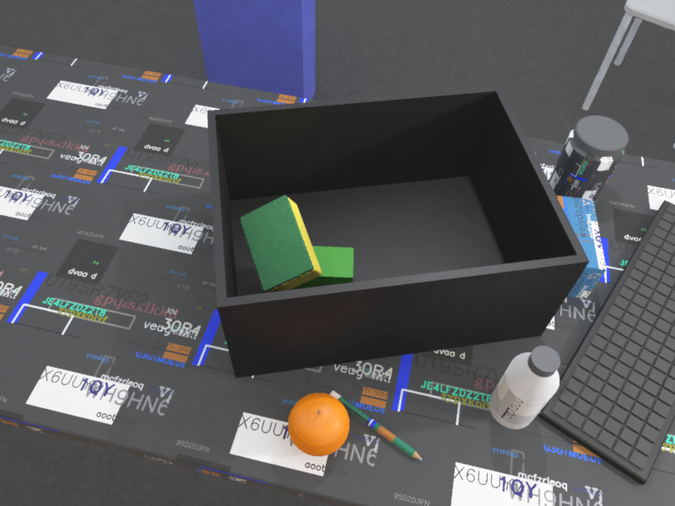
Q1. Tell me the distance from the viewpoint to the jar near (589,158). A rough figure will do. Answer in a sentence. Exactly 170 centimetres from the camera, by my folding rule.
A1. The distance from the camera to the jar near (589,158) is 170 centimetres.

